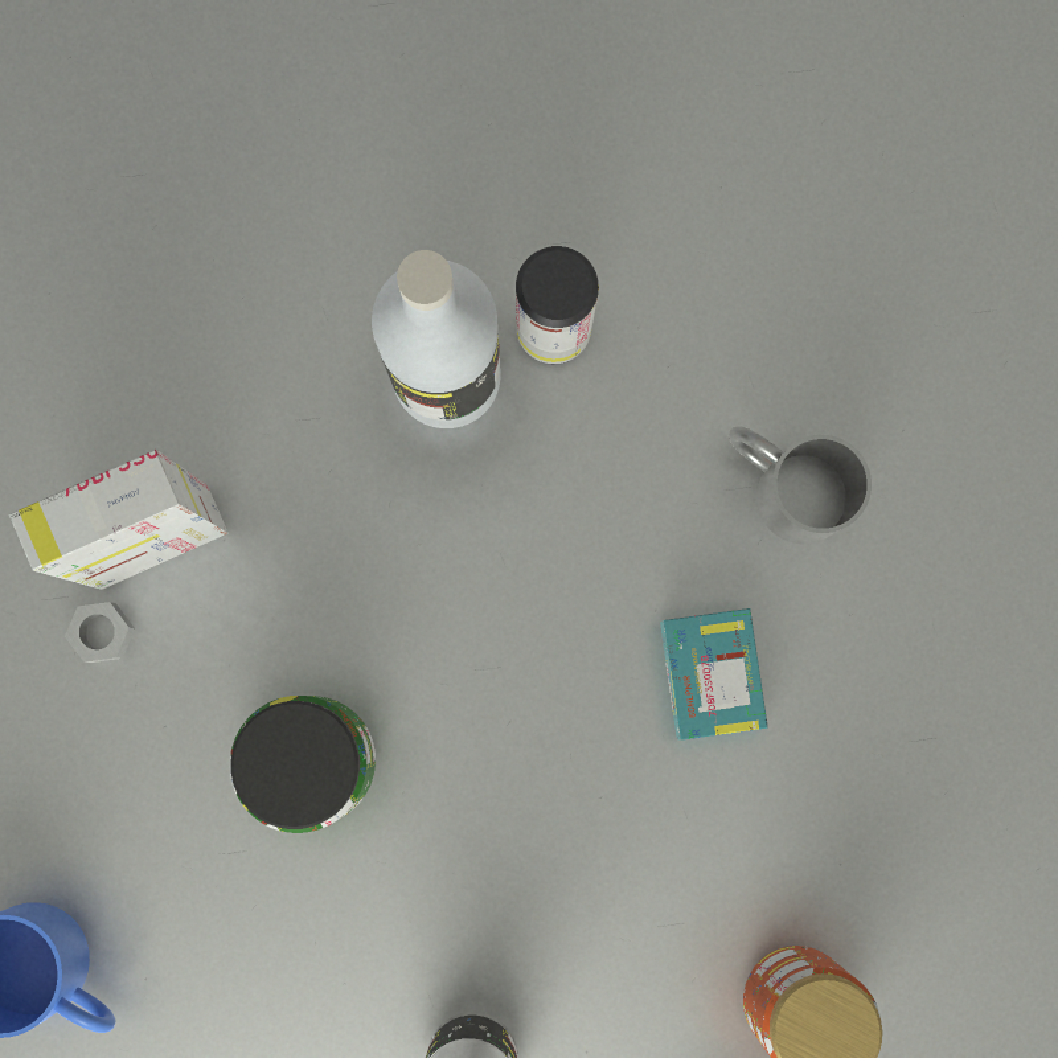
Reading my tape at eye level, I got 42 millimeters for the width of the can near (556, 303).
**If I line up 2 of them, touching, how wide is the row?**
That would be 84 millimeters.

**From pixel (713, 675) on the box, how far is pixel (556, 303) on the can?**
In the real scene, pixel (713, 675) on the box and pixel (556, 303) on the can are separated by 230 millimeters, point to point.

